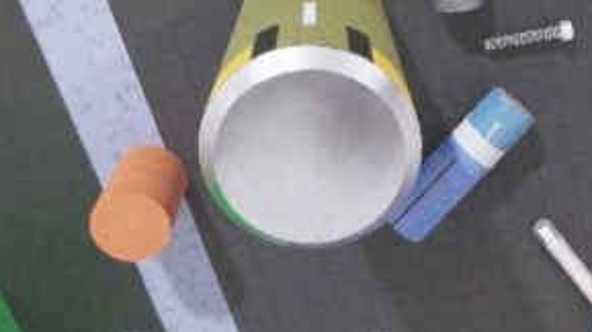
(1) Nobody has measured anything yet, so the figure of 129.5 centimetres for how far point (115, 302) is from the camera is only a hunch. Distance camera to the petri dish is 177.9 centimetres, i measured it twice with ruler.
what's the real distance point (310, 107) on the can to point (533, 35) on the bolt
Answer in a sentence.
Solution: I get 15.6 centimetres.
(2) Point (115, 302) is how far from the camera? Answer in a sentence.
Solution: The depth is 153.3 centimetres.
